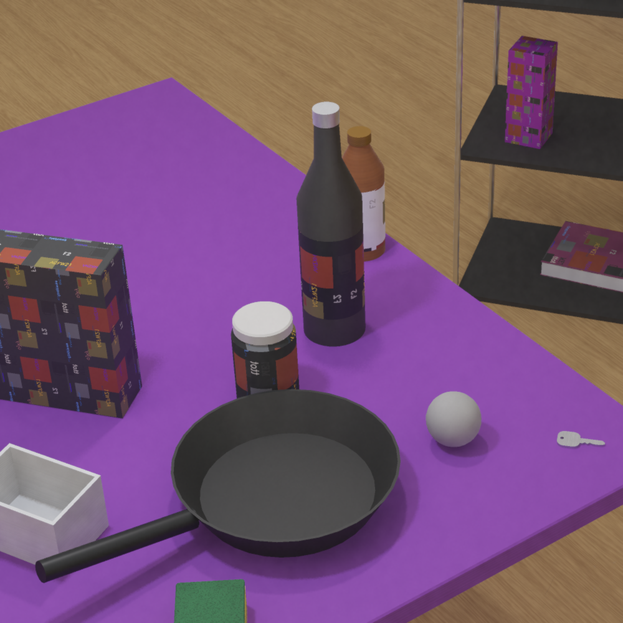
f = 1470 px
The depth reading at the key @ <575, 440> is 1.6 m.
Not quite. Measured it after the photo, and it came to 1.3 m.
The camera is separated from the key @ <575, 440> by 1.3 m.
